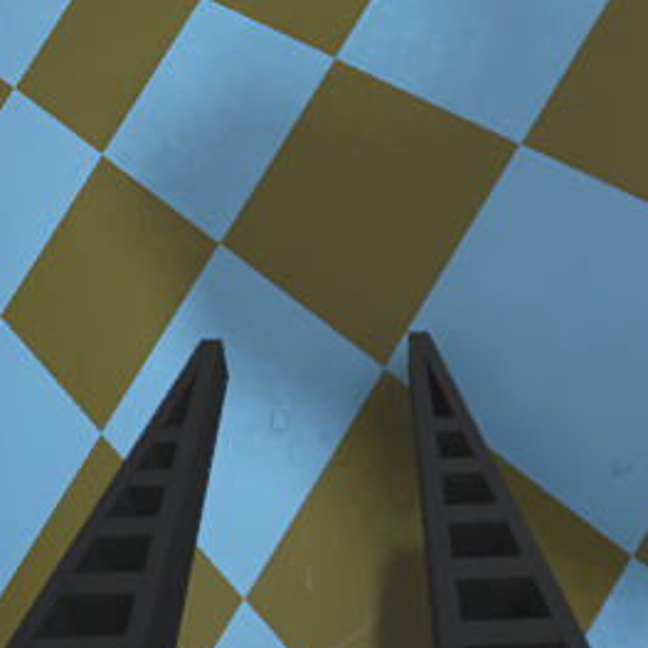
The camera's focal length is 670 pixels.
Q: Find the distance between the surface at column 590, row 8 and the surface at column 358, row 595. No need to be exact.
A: 12 centimetres
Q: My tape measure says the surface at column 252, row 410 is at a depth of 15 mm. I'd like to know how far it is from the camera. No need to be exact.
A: It looks closer to 15 centimetres, so I'd double-check that 15 mm.
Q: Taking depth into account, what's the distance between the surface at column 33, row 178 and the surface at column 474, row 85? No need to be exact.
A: 13 centimetres
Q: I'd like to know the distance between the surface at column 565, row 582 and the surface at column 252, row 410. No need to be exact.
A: 7 centimetres
